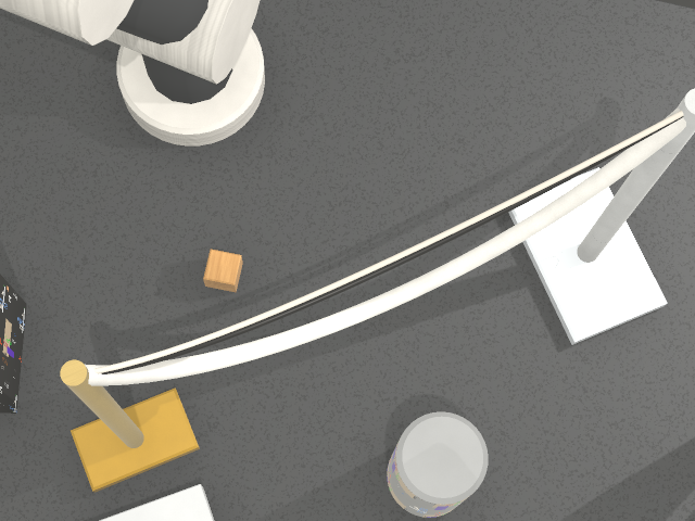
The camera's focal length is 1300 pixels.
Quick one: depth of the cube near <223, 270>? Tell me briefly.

Estimated at 106 cm.

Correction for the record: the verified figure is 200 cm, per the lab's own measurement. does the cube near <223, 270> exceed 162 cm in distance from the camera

yes

